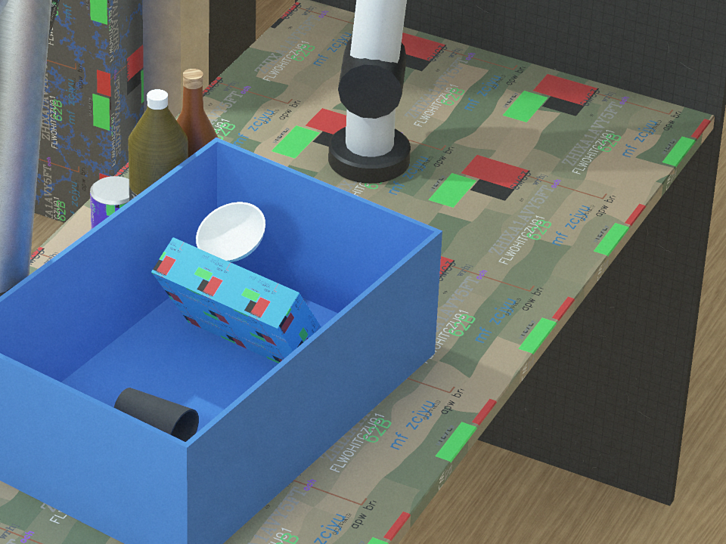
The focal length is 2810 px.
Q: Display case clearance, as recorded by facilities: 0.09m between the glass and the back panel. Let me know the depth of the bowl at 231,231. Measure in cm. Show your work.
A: Real size: about 9.2 cm
Endpoints: (204, 217), (260, 241)
Size in the image = sqrt((260 - 204)^2 + (241 - 217)^2) = 61 px
Distance from the camera = focal length * real size / size in the image = 2810 * 9.2 / 61 = 423.8 cm
